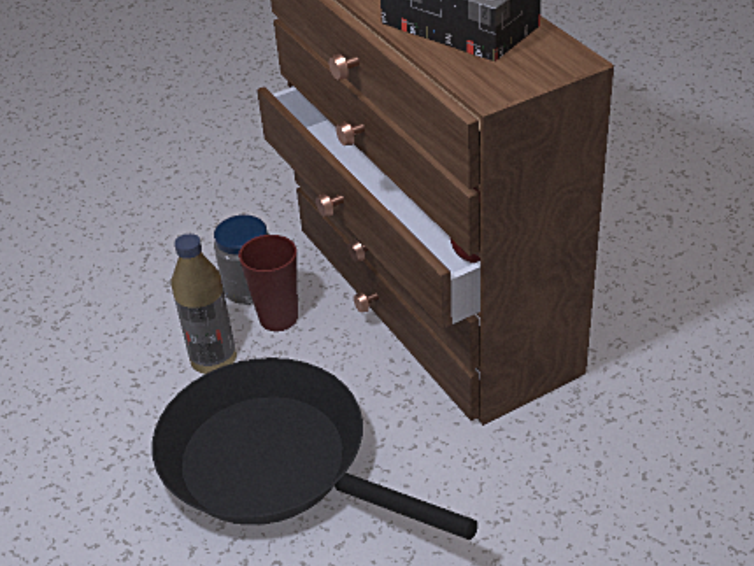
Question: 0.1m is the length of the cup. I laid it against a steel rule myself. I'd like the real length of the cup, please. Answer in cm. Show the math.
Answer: Physical size = 10.0 cm (your figure)
Answer: 10.0 cm
